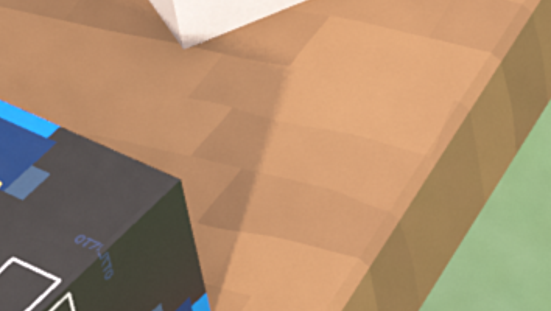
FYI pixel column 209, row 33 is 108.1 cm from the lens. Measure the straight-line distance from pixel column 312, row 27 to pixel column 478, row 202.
about 5.9 cm

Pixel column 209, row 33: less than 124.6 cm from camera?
yes

